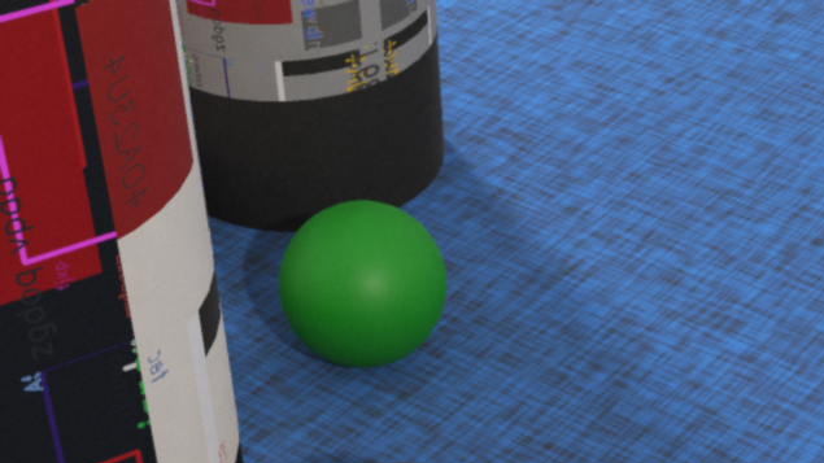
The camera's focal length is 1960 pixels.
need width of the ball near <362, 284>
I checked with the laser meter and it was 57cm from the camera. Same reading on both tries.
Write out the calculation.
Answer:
Distance from the camera = 57.0 cm, as given
Edge pixels: (279, 284), (445, 284)
Apparent size = 445 - 279 = 166 px
Actual size = distance from the camera * apparent size / focal length = 57.0 * 166 / 1960 = 4.8 cm
